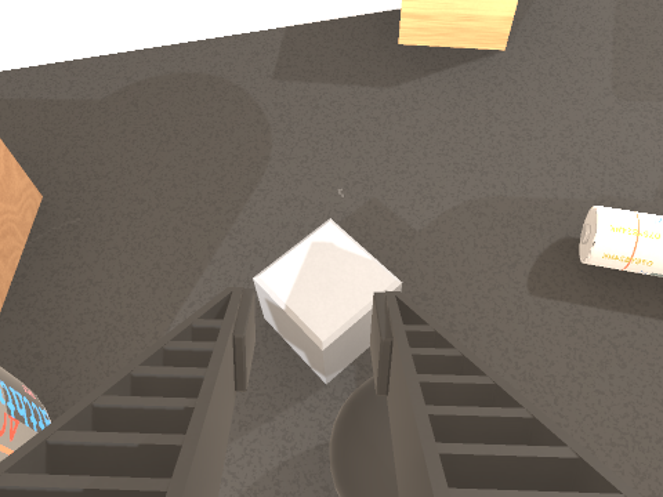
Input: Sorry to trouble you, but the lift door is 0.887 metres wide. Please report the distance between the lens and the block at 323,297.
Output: ~0.165 metres
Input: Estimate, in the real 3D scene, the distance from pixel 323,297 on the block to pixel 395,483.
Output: ~0.053 metres
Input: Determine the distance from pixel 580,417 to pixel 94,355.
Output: ~0.145 metres
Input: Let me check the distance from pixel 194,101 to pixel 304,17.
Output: ~0.067 metres
